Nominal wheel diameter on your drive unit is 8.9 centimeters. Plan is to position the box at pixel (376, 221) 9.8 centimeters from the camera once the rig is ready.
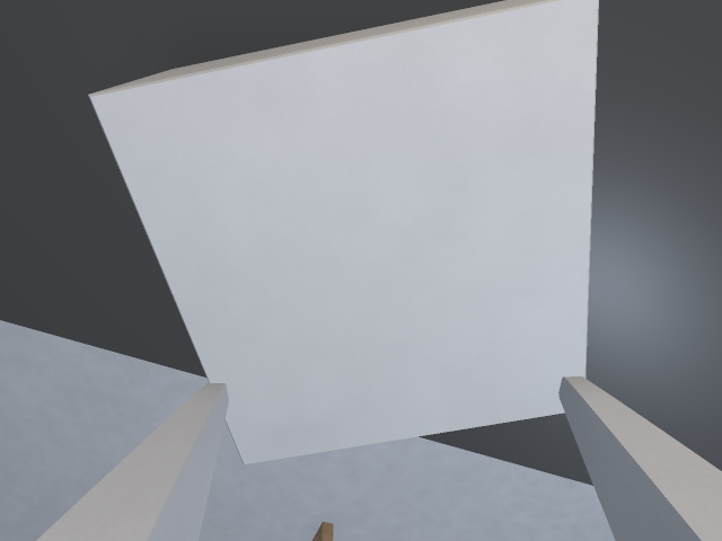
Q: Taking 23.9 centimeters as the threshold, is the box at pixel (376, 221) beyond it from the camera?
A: No.
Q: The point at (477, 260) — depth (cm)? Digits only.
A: 19.5
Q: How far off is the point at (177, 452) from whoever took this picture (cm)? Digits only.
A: 10.2
